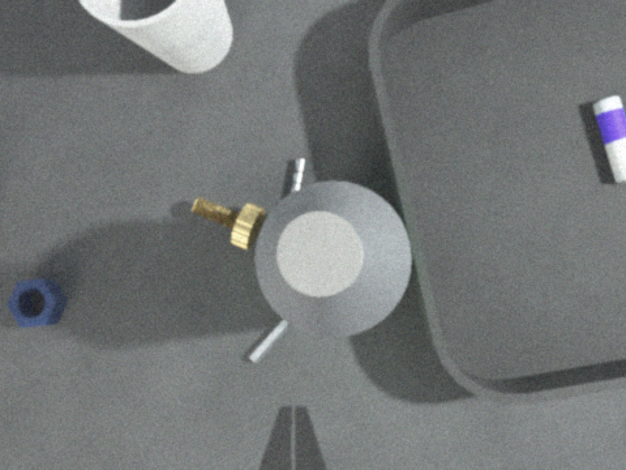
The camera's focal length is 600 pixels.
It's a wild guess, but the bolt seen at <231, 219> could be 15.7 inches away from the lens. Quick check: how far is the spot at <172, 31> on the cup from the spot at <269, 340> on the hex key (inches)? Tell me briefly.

Around 7.8 inches.

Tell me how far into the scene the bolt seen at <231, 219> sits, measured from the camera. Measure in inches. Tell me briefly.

Approximately 15.3 inches.

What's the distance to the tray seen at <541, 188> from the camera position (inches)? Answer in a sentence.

Its depth is about 15.1 inches.

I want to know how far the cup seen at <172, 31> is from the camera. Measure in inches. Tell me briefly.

Estimated at 13 inches.

